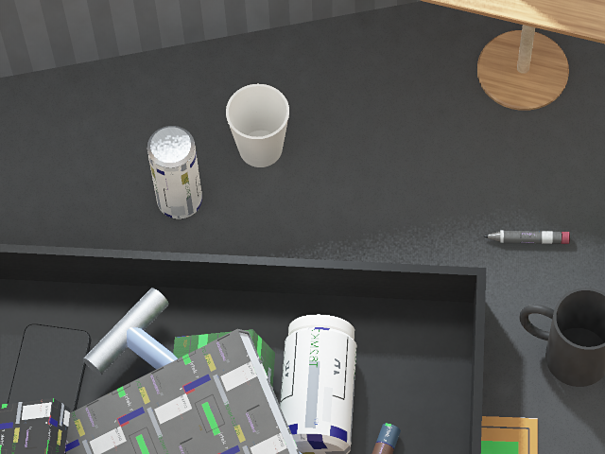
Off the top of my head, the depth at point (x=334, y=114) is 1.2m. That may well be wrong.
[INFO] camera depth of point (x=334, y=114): 2.5m.
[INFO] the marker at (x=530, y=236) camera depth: 2.4m.
